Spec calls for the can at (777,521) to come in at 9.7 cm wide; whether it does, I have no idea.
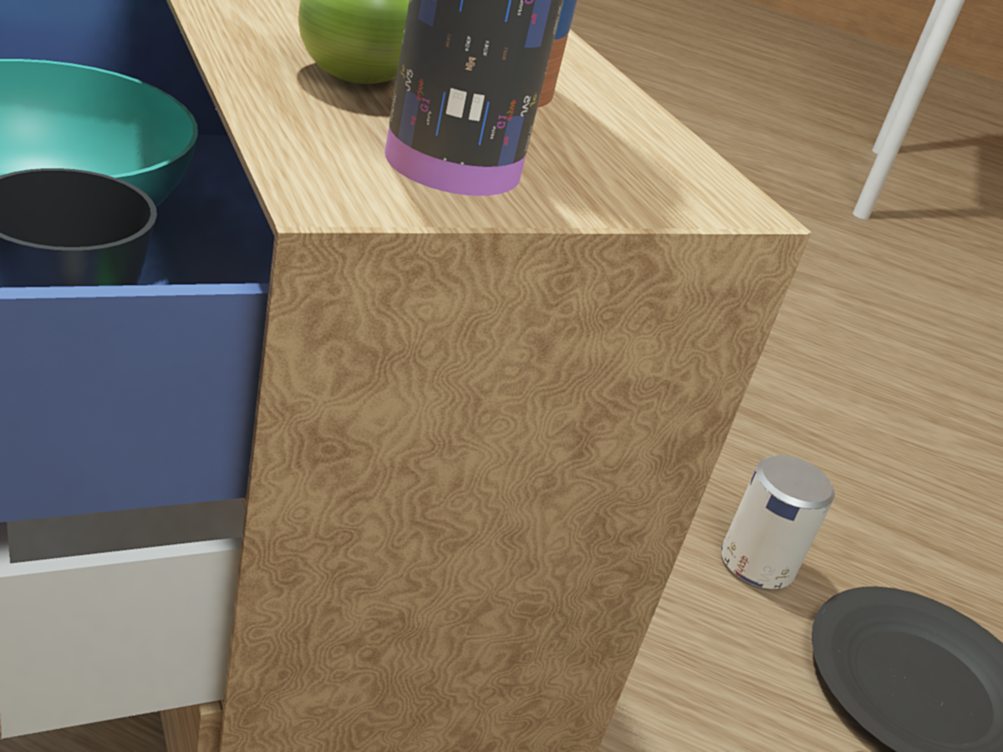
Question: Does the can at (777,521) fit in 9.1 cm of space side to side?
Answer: yes

